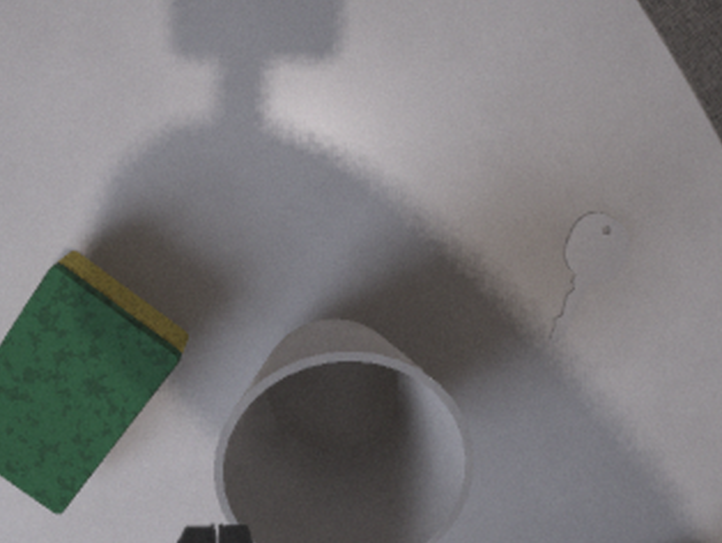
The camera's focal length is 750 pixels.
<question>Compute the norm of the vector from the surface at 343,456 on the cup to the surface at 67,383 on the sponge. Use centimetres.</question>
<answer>11.7</answer>
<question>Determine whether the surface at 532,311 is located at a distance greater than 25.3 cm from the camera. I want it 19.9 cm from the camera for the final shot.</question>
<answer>yep</answer>
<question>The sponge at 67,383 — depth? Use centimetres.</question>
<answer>26.7</answer>
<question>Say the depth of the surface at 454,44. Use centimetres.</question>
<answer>28</answer>
